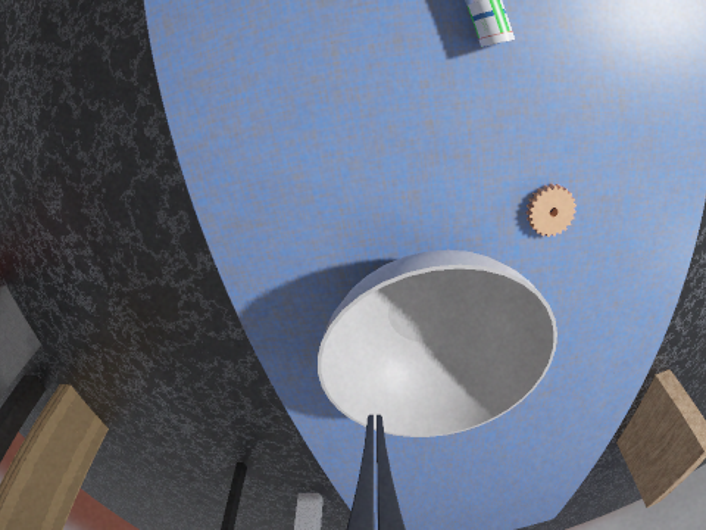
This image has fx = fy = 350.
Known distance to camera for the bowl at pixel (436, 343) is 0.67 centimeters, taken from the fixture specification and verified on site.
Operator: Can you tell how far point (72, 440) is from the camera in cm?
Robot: 142 centimeters
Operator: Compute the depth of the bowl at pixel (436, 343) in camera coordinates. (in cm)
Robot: That 0.67 centimeters doesn't fit this picture. I'd estimate 35 centimeters.
